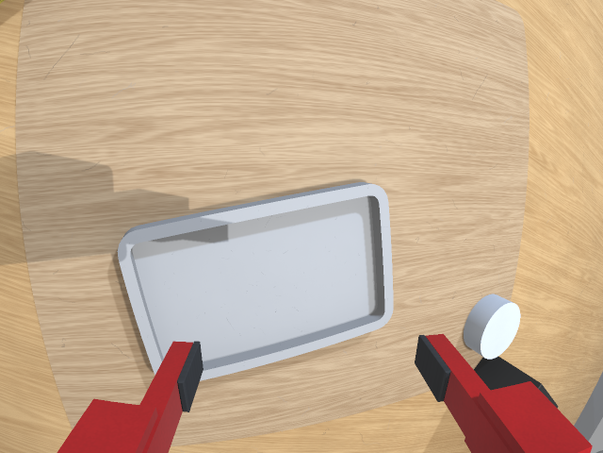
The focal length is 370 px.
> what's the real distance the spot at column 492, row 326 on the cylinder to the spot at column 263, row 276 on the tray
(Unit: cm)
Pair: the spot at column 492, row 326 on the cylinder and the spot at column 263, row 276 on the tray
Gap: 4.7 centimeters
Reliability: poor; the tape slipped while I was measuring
21.6
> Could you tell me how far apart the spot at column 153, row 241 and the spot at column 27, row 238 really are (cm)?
8.2
